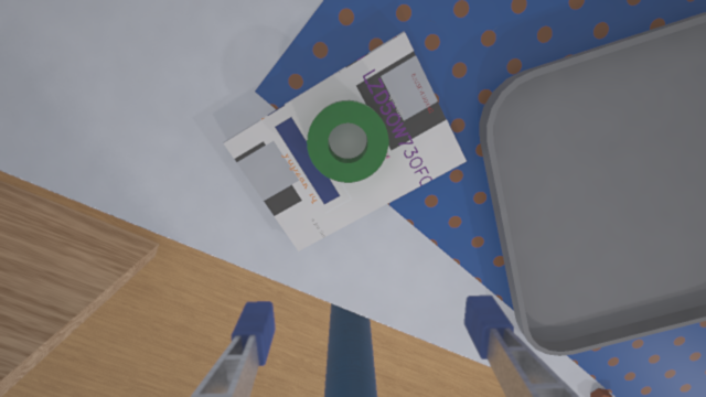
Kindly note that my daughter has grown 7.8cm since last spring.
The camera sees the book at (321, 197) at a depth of 31.1cm.
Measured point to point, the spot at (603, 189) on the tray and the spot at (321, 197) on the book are 25.9cm apart.
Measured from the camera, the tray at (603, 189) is 32.2cm away.
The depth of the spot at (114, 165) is 31.2cm.
